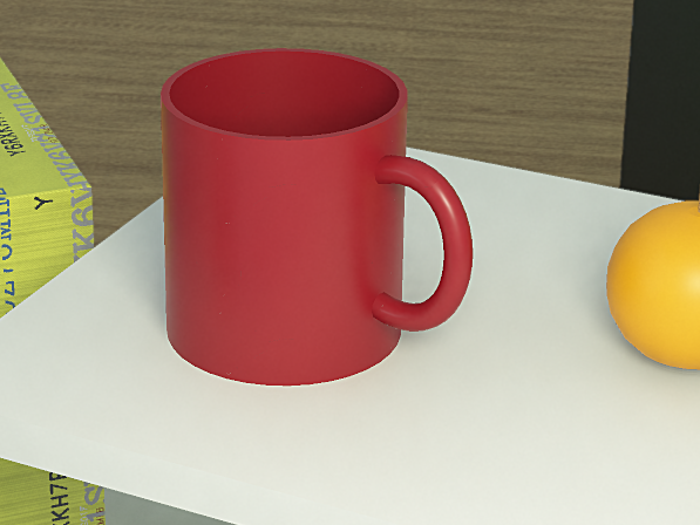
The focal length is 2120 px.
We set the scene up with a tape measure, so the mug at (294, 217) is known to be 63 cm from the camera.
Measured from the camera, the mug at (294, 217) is 63 cm away.
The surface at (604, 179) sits 314 cm from the camera.
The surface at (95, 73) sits 350 cm from the camera.
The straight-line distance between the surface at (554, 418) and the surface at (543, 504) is 5 cm.
